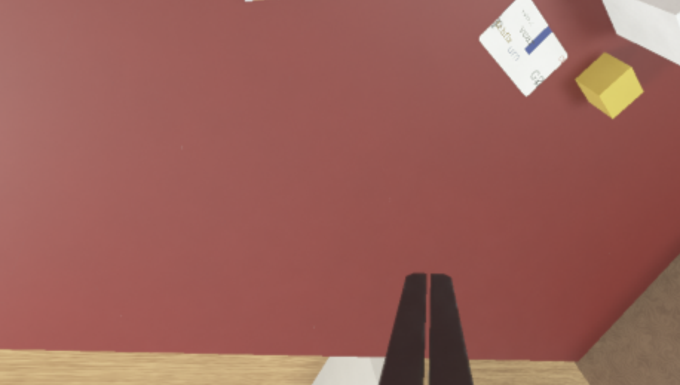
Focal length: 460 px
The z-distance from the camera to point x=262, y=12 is 0.332 meters.
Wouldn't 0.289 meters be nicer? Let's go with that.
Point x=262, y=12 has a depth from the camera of 0.332 meters.
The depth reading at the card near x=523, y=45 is 0.379 meters.
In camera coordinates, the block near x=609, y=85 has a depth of 0.379 meters.
